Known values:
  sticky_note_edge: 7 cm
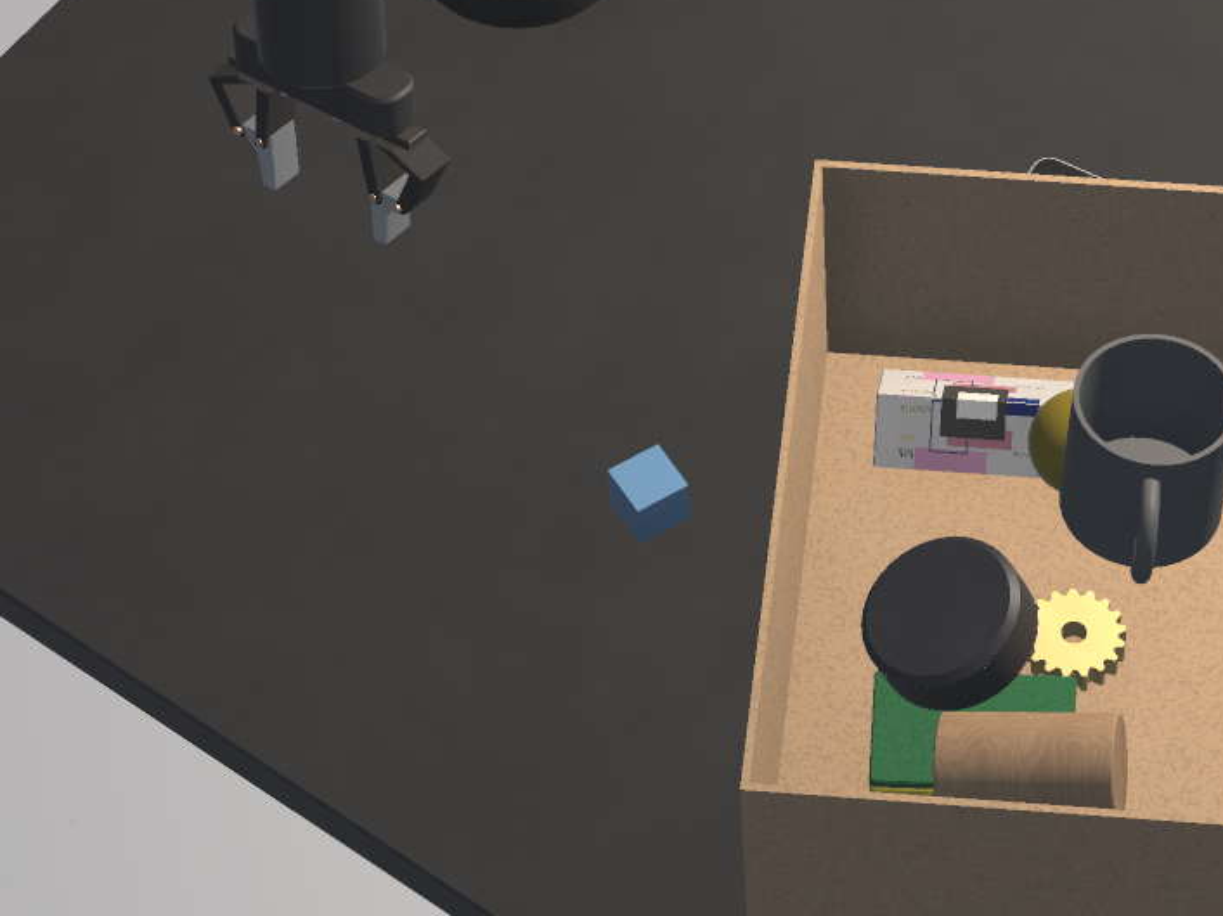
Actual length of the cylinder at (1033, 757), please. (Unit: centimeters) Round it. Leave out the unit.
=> 10
